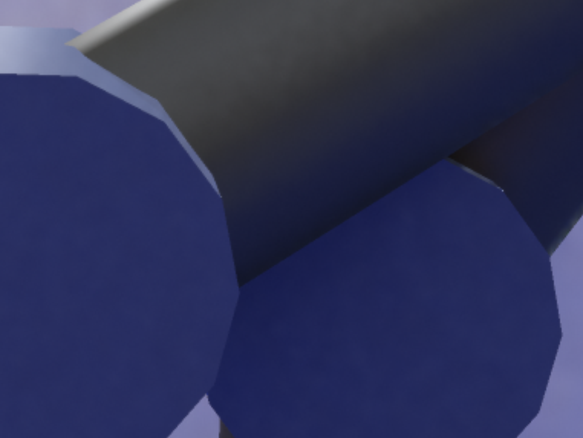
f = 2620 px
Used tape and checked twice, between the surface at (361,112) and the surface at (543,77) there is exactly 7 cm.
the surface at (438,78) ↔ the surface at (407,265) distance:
6.9 cm
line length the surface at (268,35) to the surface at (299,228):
5.4 cm
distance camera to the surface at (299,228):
71.3 cm
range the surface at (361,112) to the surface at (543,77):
7 cm
